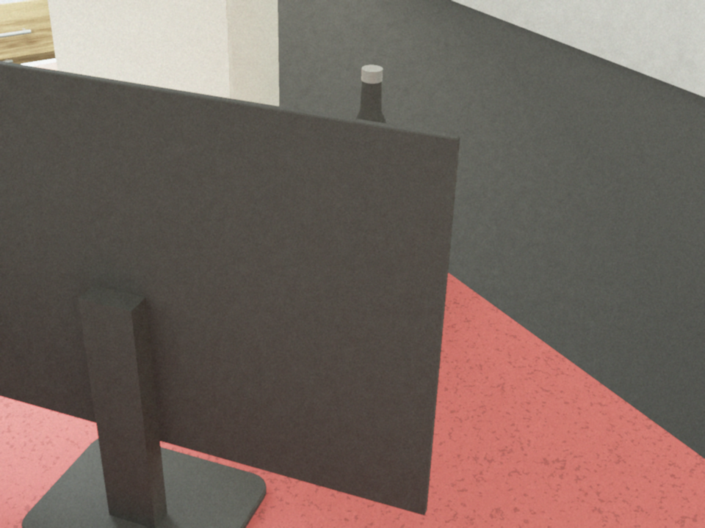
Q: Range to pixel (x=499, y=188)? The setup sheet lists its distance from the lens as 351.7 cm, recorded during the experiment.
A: 351.7 cm.
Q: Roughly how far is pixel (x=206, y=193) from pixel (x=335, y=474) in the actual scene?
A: 29.7 cm.
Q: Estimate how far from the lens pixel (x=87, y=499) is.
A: 102.6 cm.
